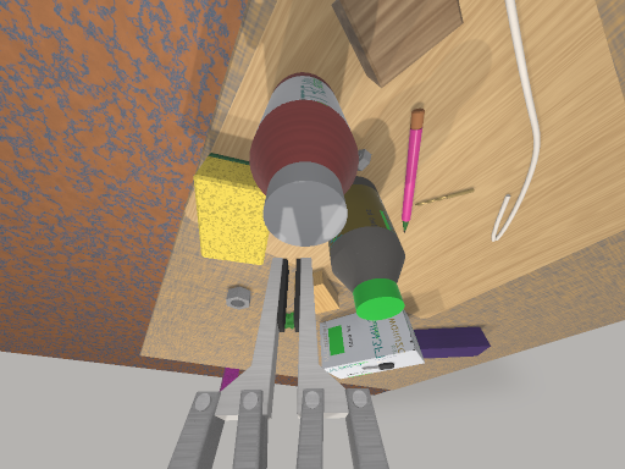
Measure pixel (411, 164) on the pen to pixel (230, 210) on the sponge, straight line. The distance is about 15.8 centimeters.
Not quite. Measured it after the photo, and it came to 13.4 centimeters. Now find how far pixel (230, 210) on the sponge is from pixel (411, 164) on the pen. The stated value is 13.4 centimeters.
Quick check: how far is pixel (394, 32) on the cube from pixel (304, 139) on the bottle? Straight line: 6.6 centimeters.
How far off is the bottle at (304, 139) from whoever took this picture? The camera is 7.1 centimeters from the bottle at (304, 139).
